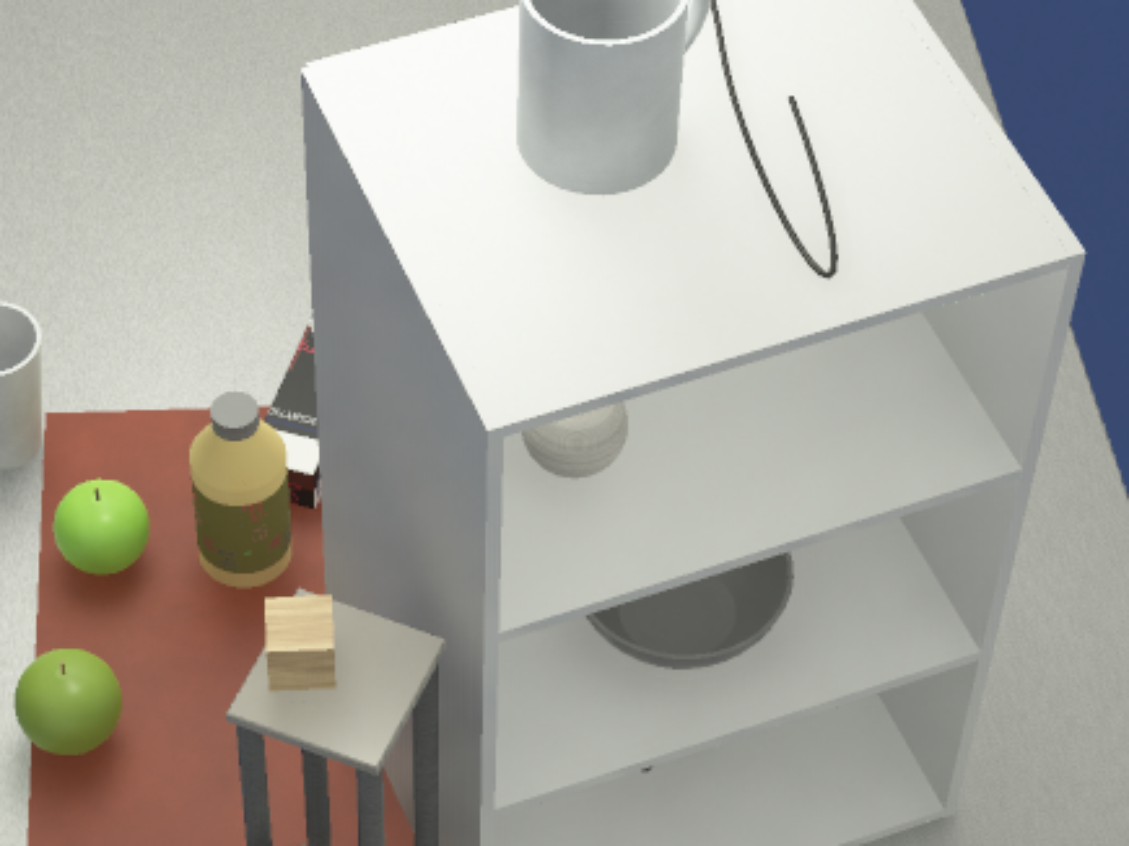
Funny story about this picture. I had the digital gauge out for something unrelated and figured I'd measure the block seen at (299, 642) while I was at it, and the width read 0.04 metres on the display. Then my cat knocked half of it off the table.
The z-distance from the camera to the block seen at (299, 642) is 1.92 metres.
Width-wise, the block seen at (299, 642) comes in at 0.04 metres.
